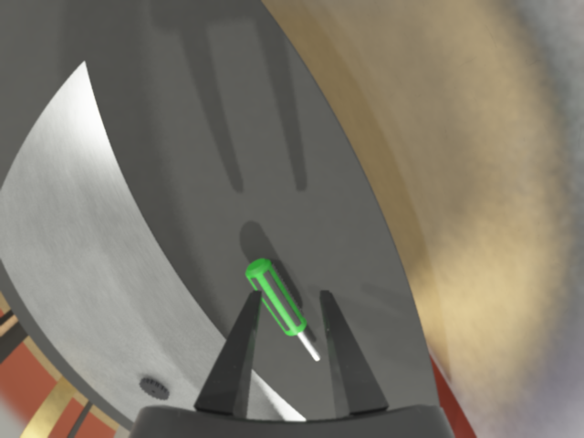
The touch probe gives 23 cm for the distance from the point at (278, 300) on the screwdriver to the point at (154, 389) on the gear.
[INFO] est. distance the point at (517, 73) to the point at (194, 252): 26.2 cm
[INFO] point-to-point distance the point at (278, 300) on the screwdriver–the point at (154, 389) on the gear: 23 cm
